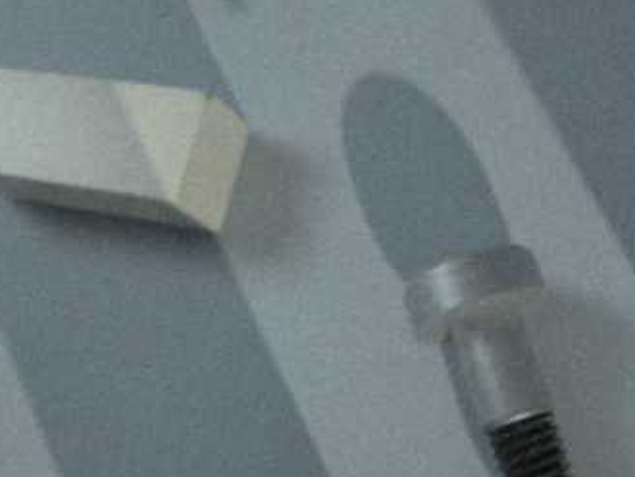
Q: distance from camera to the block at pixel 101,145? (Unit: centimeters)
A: 27.4cm
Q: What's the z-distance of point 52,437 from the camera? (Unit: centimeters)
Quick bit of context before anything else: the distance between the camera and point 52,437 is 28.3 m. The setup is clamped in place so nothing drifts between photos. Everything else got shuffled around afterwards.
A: 28.3 m can't be right. It looks like about 28.3cm.
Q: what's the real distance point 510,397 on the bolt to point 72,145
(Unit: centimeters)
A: 15.8cm
